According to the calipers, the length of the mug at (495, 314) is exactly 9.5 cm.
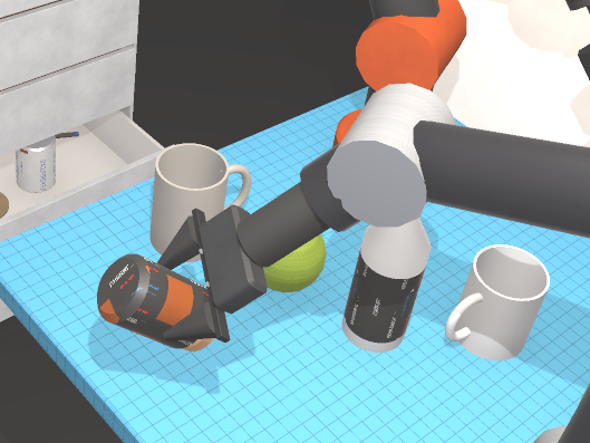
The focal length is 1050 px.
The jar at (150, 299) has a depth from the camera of 68.8 cm.
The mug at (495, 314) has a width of 6.1 cm.
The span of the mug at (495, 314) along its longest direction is 9.5 cm.
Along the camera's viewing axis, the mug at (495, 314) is 84.3 cm out.
